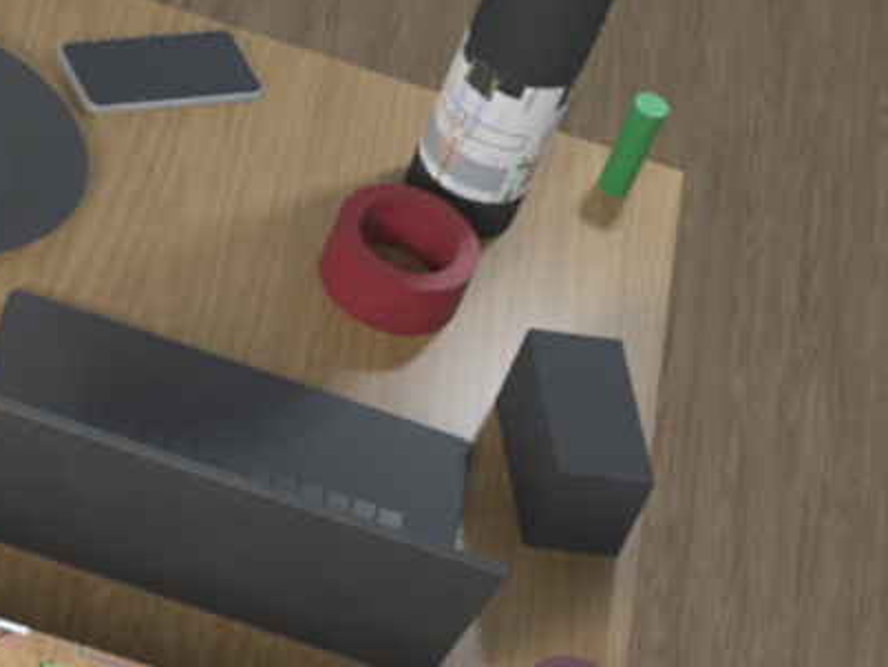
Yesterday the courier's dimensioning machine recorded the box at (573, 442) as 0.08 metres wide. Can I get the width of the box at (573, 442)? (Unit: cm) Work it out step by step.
Real span = 8.0 cm (from the question)
Answer: 8.0 cm
